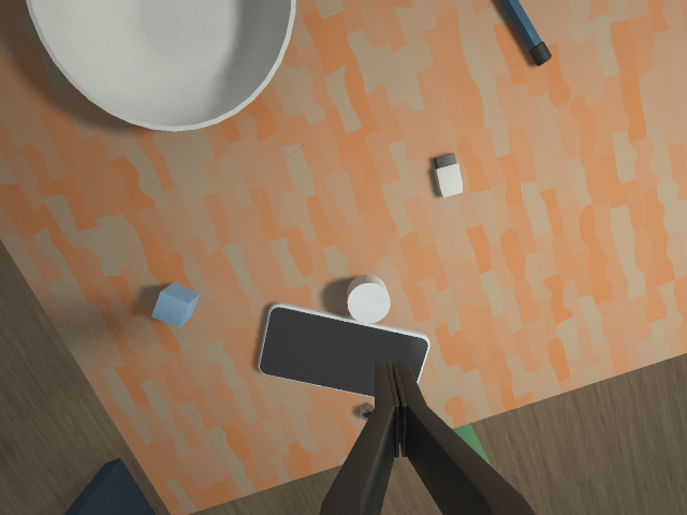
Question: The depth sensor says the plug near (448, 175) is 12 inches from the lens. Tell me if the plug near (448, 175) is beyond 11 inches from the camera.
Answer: Yes

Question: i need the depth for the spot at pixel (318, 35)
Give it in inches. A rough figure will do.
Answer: 11

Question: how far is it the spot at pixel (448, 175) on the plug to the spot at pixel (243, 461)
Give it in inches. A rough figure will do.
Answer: 14

